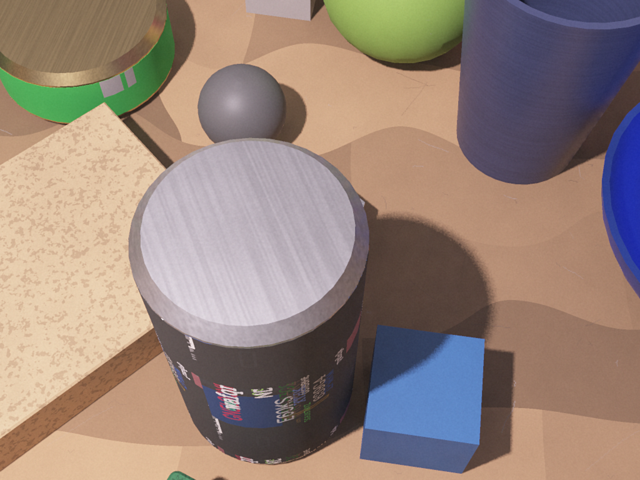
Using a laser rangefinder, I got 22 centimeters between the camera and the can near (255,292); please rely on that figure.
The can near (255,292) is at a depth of 22 centimeters.
